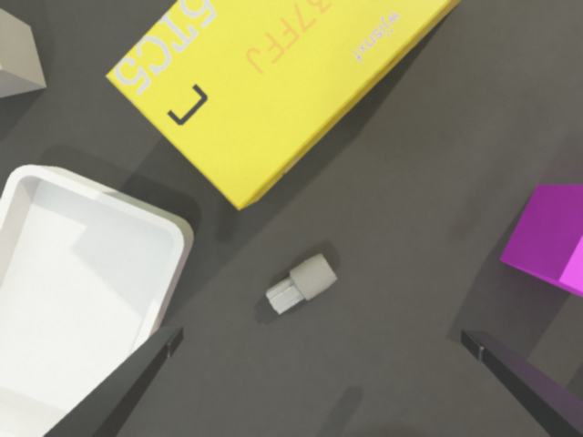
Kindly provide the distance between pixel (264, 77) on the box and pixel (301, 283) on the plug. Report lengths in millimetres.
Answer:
98
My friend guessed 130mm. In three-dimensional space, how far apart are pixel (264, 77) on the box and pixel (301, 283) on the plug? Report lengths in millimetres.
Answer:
98
